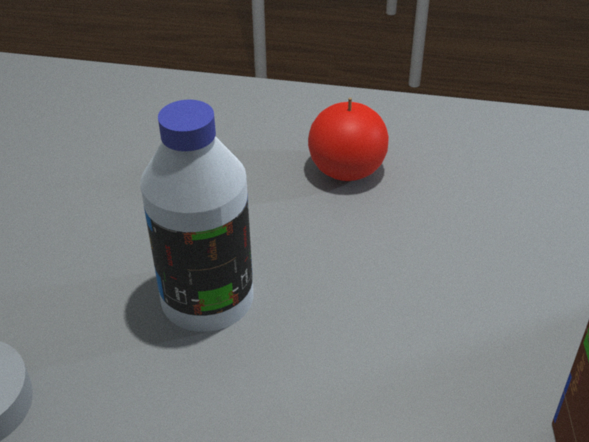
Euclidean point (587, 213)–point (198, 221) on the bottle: 29.9 cm
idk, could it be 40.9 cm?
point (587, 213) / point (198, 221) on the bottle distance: 29.9 cm
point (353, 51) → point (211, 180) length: 173.6 cm
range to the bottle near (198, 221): 43.4 cm
